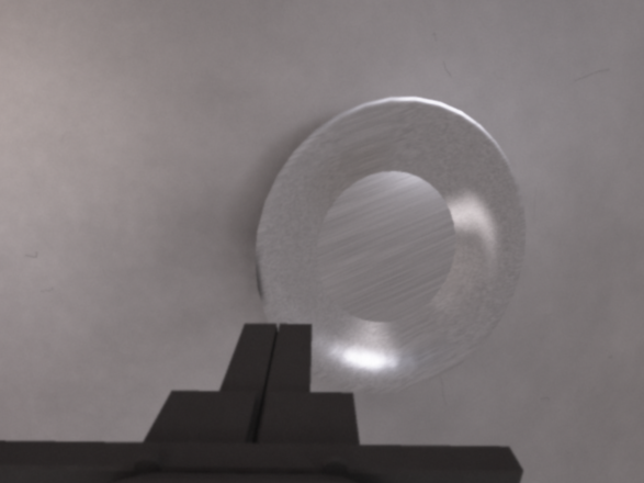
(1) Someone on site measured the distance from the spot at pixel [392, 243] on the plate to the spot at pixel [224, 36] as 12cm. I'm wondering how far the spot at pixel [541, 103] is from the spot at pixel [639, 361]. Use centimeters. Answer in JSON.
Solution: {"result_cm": 20.8}
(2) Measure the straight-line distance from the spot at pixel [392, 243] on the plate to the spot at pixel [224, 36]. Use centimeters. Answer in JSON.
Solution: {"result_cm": 12}
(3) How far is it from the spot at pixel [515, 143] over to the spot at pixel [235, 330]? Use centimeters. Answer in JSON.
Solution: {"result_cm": 18.1}
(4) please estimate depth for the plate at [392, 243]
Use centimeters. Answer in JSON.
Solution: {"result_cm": 17.5}
